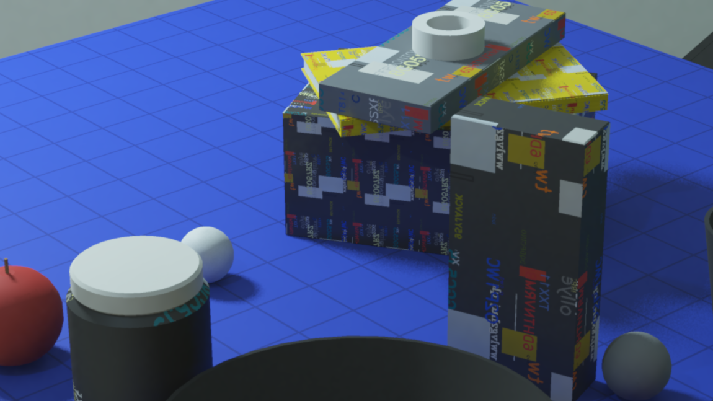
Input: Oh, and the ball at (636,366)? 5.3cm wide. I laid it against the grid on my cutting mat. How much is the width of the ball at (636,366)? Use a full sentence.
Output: The physical width of the ball at (636,366) comes out to 5.3cm.
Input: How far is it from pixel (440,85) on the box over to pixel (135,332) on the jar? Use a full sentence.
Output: Measured in 3D, the distance from pixel (440,85) on the box to pixel (135,332) on the jar is 40.3cm.
